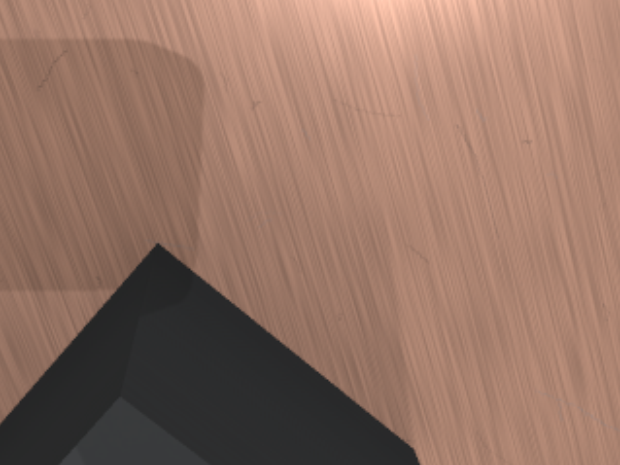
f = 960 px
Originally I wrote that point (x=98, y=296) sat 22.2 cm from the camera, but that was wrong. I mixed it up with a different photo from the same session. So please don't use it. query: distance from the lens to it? Seen from the camera, point (x=98, y=296) lies at a depth of 16.3 cm.
